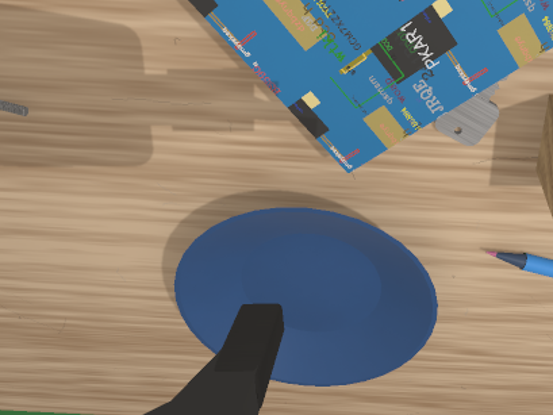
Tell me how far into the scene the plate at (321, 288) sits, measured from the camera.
34.1 centimeters
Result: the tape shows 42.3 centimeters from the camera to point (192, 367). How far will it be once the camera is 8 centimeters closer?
34.3 centimeters
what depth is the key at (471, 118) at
25.1 centimeters
